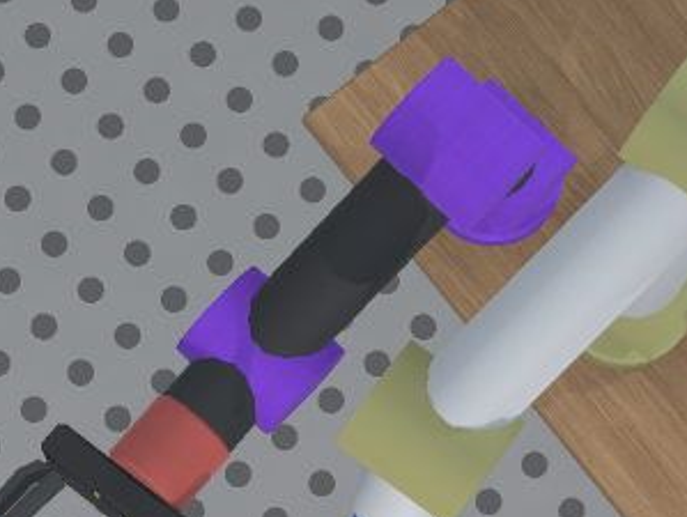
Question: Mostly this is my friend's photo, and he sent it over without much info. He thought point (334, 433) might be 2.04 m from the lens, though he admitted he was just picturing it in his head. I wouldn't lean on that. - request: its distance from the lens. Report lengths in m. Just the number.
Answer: 4.28

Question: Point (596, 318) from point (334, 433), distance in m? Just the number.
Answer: 1.56

